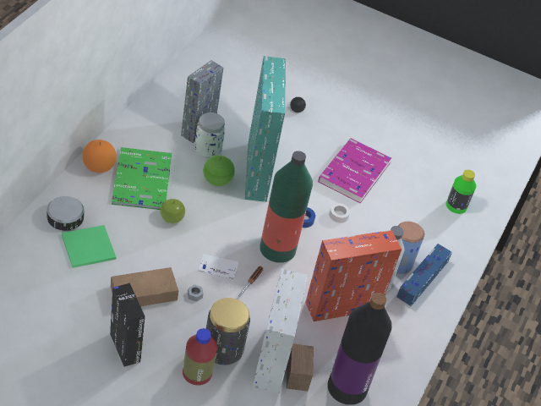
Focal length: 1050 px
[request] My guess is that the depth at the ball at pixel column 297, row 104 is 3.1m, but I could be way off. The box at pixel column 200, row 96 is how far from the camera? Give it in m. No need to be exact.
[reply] 2.6m
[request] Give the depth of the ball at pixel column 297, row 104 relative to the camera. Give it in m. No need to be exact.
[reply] 2.8m
